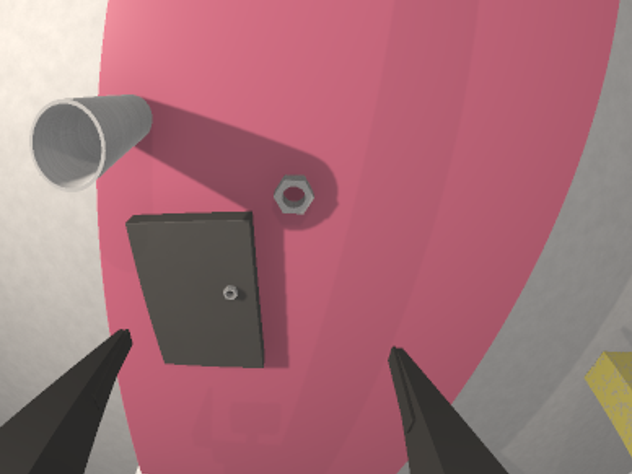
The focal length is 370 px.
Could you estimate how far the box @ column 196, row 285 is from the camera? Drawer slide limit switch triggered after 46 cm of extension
36.5 cm or so.
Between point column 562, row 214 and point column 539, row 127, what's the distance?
roughly 98.4 cm
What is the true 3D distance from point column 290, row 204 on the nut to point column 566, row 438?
Close to 264.7 cm.
